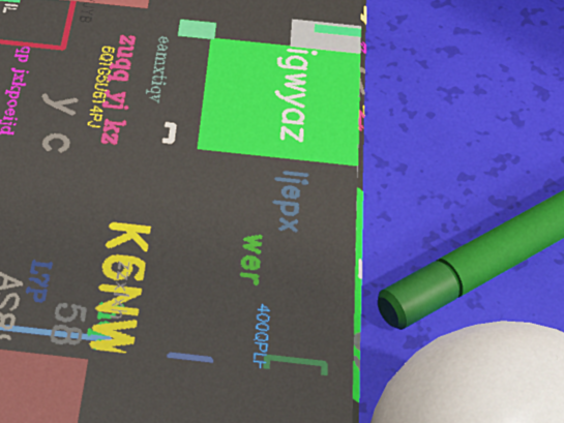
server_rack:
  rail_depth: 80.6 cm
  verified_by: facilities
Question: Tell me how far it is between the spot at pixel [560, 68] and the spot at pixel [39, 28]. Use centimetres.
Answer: ~14.4 cm

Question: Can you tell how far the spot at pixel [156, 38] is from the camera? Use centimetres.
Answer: ~17 cm

